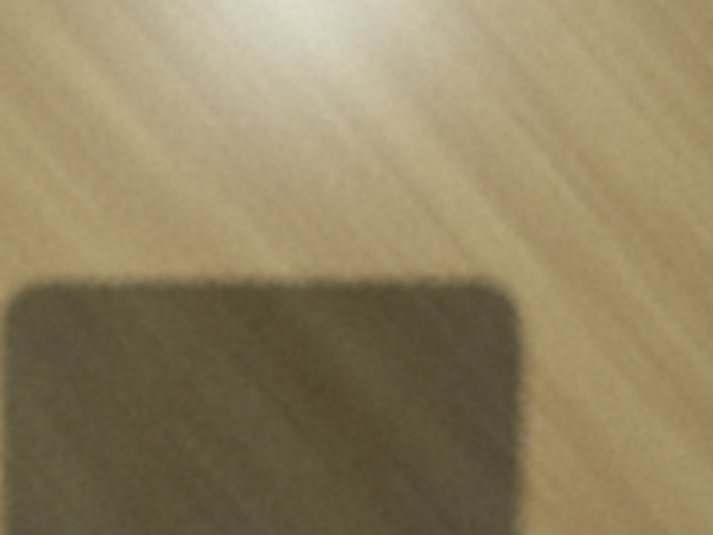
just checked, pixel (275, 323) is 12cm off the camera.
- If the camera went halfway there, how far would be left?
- 6cm
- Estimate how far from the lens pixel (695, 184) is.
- Around 12.2cm
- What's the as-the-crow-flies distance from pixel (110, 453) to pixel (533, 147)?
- Around 6.3cm
